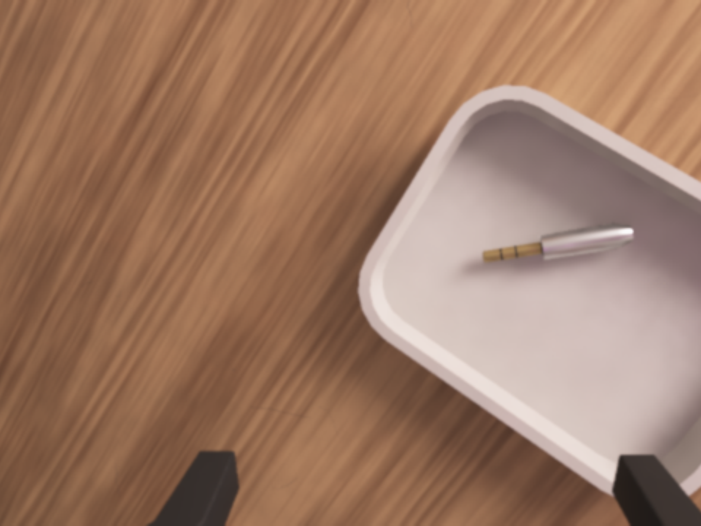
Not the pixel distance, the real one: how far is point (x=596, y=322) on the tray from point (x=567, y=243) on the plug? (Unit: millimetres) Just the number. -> 46
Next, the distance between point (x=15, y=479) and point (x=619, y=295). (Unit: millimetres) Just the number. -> 431
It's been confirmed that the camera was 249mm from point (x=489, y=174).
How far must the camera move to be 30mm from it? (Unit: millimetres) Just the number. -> 219
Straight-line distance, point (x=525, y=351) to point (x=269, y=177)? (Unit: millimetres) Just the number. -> 176
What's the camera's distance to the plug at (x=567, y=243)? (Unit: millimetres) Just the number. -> 228
